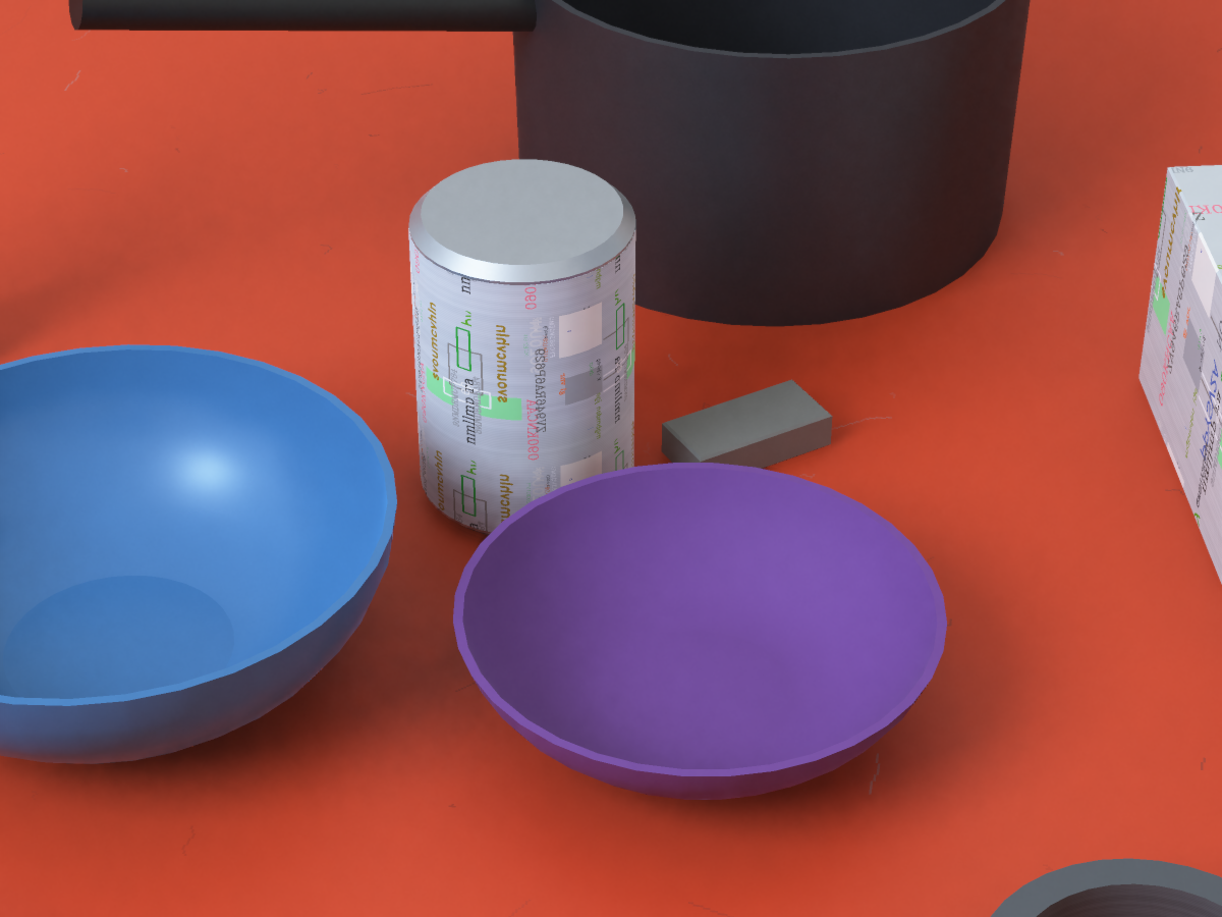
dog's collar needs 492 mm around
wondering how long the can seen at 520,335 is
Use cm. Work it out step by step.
Distance from the camera ≈ 93.8 cm
Opposite edges: (518, 159), (534, 500)
Apparent size = sqrt((534 - 518)^2 + (500 - 159)^2) = 341 px
Focal length ≈ 2820 px
Real size = distance from the camera * apparent size / focal length = 93.8 * 341 / 2820 = 11.3 cm
